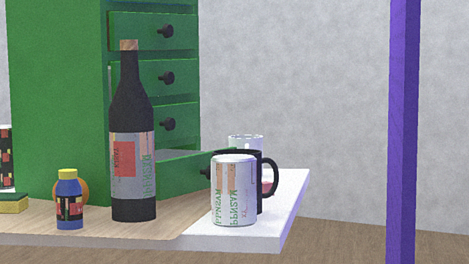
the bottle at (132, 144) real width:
0.07m
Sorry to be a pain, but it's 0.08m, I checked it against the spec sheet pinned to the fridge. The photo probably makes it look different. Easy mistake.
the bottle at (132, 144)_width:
0.08m
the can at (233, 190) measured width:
0.08m
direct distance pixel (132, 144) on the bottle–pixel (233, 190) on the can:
0.2m
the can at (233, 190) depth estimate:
1.42m
